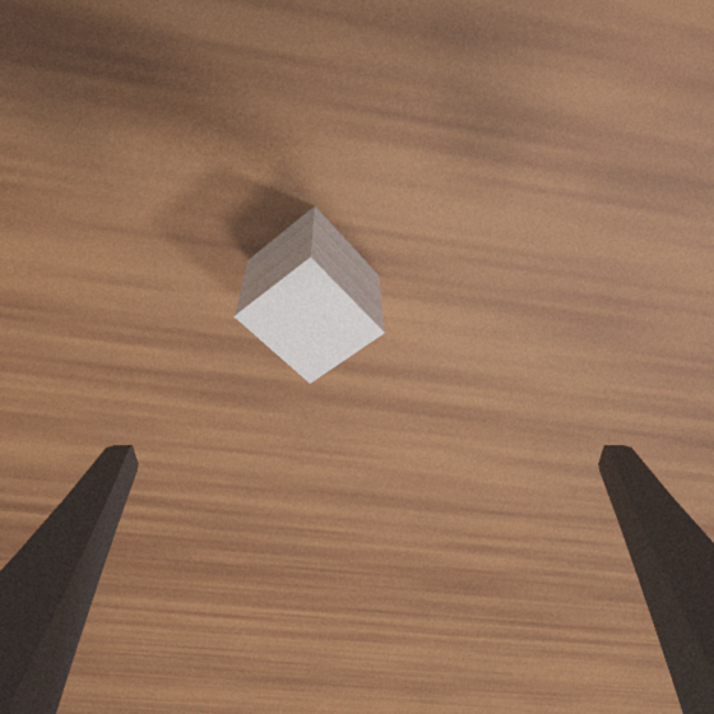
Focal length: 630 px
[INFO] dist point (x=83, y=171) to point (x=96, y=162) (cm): 0.4
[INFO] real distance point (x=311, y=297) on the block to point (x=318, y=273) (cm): 0.6
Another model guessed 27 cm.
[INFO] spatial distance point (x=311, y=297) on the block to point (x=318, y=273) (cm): 0.6
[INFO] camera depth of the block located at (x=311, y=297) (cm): 13.6
